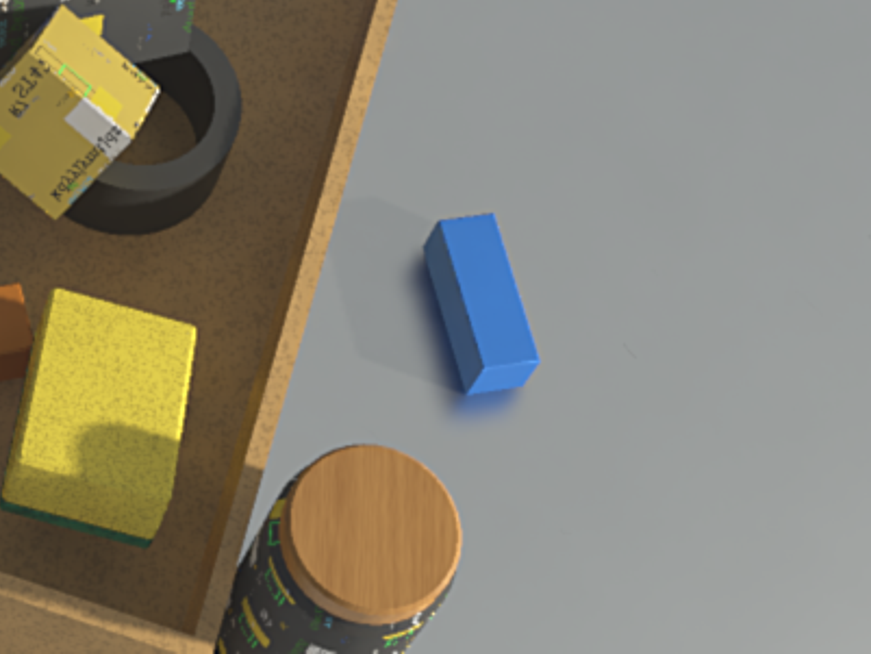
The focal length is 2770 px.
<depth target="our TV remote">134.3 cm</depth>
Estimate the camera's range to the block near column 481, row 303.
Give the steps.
Actual size ≈ 8.6 cm
Opposite edges: (455, 217), (506, 388)
Apparent size = √((506 − 455)² + (388 − 217)²) = 178 px
Distance = focal length × actual size / apparent size = 2770 × 8.6 / 178 = 133.8 cm
